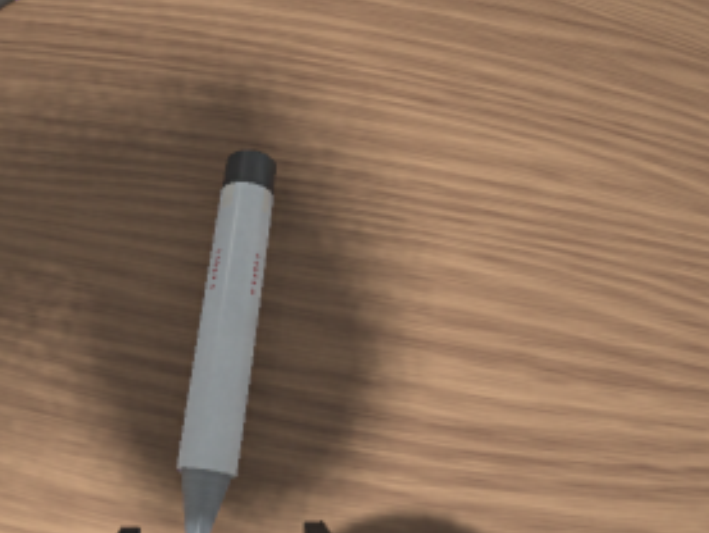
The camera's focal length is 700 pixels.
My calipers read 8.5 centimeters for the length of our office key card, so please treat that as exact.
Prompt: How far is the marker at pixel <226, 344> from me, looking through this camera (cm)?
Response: About 20.2cm

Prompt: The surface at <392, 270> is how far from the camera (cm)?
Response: About 24.1cm

